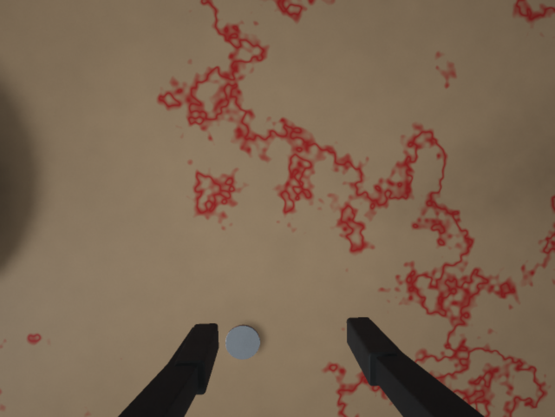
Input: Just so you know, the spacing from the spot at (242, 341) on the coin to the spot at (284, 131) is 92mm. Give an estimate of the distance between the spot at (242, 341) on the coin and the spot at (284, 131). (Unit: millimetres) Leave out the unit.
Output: 92
